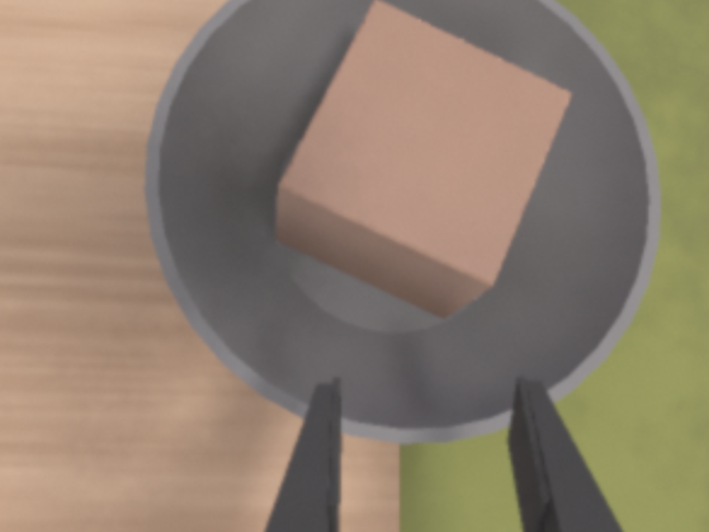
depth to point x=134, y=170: 22 centimeters.
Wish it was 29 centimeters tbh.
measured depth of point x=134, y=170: 22 centimeters.
